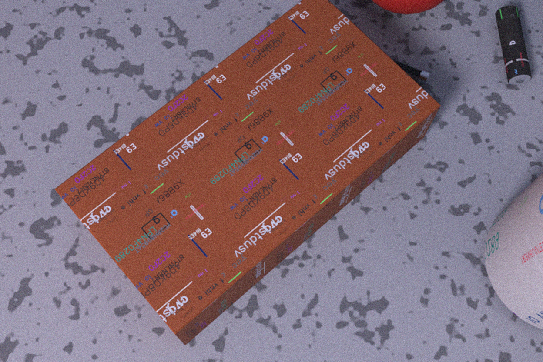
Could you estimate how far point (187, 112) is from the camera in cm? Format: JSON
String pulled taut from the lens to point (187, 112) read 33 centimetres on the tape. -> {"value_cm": 33}
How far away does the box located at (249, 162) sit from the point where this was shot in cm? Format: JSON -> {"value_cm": 32.2}
